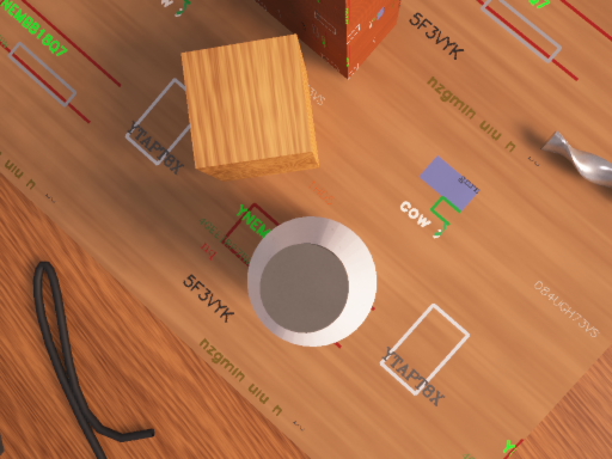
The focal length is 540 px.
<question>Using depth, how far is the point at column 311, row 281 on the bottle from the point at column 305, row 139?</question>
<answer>78 millimeters</answer>
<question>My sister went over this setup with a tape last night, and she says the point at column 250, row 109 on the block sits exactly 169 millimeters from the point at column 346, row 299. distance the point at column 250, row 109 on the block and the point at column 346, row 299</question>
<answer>169 millimeters</answer>
